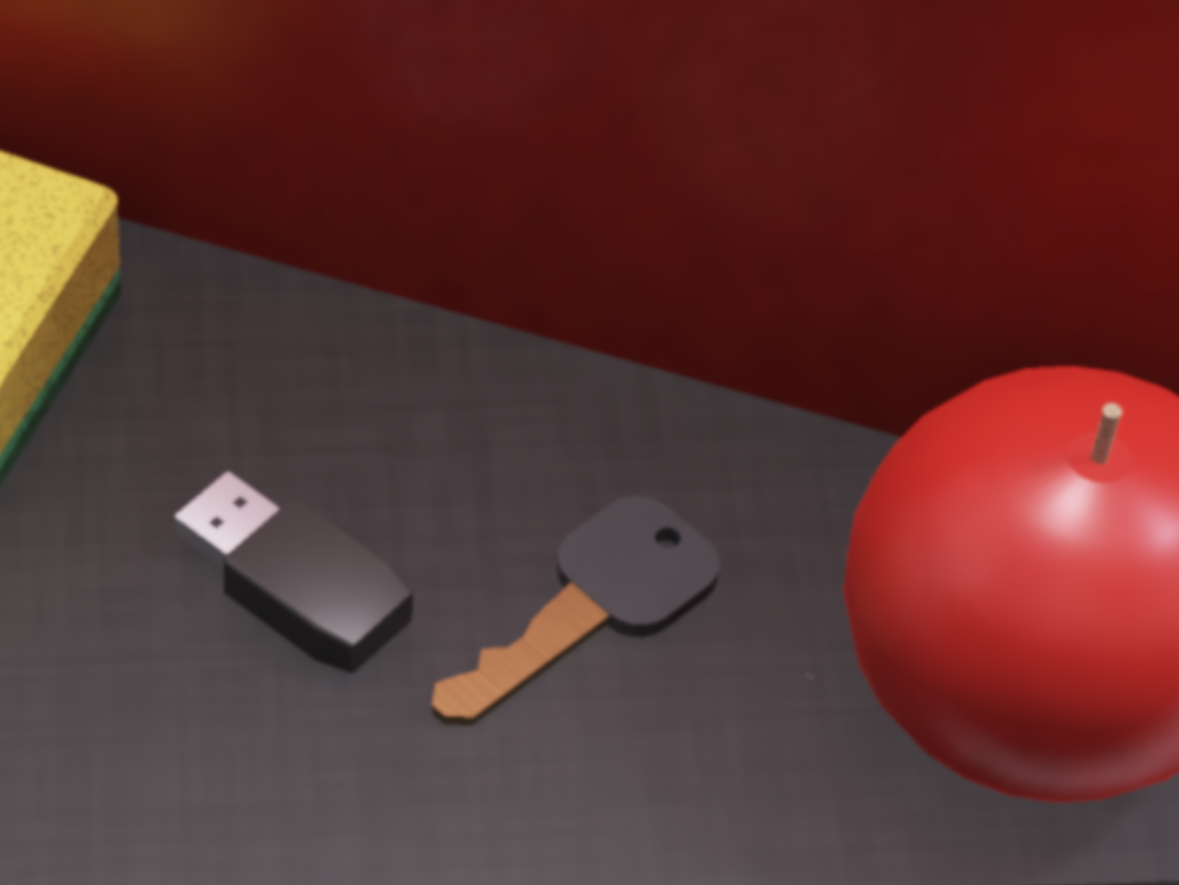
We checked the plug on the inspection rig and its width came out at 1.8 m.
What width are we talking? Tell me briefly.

It looks closer to 1.8 cm, so I'd double-check that 1.8 m.

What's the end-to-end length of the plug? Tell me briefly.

My estimate is 3.9 cm.

